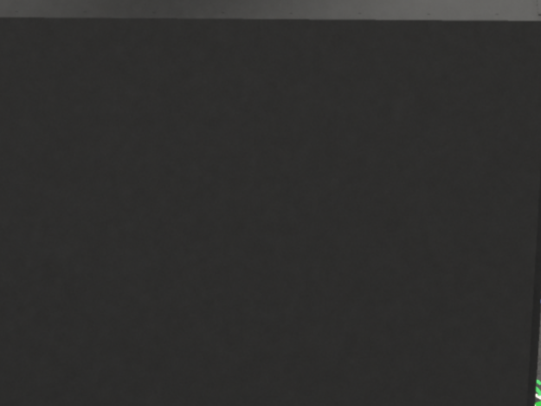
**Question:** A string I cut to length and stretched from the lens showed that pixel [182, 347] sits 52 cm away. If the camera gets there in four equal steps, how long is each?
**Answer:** That would be 13 cm.

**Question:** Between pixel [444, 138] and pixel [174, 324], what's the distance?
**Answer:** It comes to 9.2 cm.

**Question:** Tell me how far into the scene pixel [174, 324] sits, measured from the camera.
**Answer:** The camera is 51.6 cm from pixel [174, 324].

